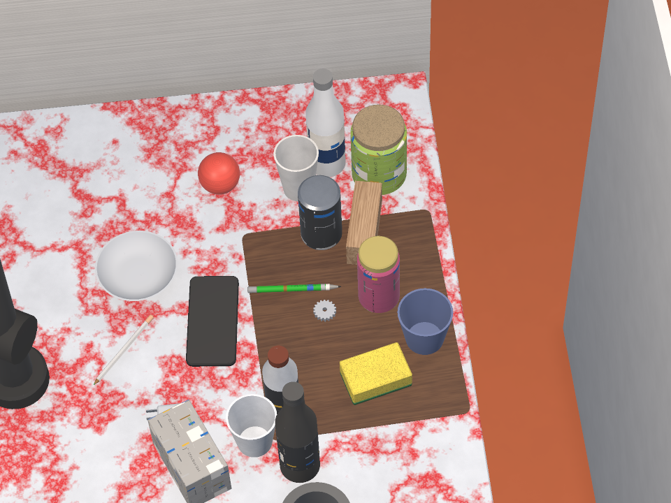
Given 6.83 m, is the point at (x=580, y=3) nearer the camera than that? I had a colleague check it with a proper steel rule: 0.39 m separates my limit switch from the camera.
Yes.
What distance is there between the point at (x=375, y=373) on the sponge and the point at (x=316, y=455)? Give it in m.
0.17 m.
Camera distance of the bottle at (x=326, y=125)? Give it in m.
3.1 m.
